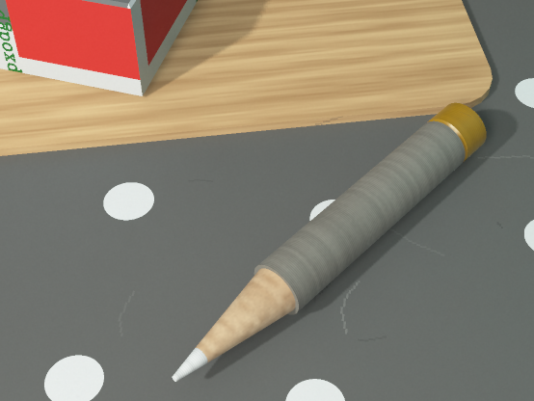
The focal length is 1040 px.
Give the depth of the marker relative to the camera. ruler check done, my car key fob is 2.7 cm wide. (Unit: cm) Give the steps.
Physical size ~ 1.2 cm
Opposite edges: (306, 224), (344, 269)
Size in pixels = sqrt((344 - 306)**2 + (269 - 224)**2) = 59 px
Depth = focal length * physical size / size in pixels = 1040 * 1.2 / 59 = 21.2 cm
